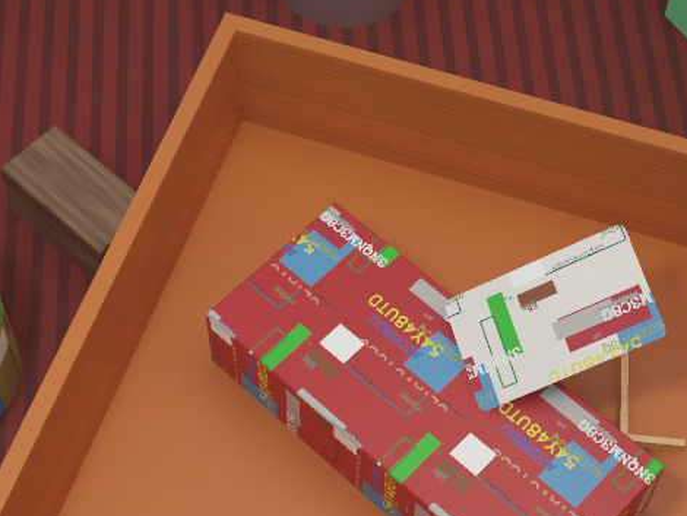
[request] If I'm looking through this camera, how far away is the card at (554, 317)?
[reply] Somewhere near 660 mm.
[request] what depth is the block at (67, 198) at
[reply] Estimated at 728 mm.
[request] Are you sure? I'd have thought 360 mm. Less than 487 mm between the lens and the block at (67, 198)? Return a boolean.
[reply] False
